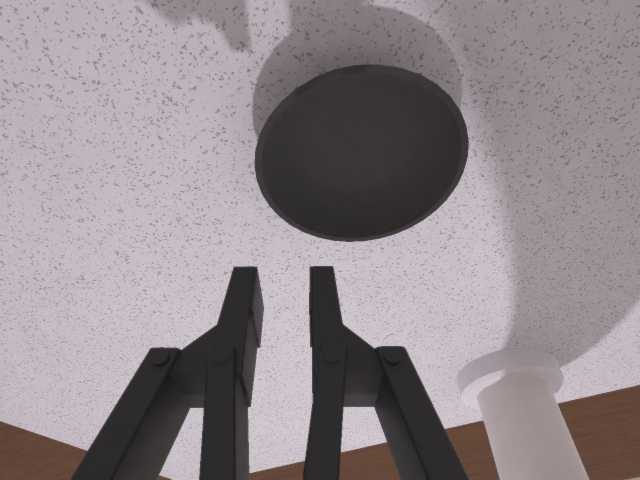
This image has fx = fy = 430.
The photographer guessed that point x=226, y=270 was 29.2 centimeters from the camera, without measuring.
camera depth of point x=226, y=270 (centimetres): 28.1
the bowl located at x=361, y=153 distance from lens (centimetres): 21.5
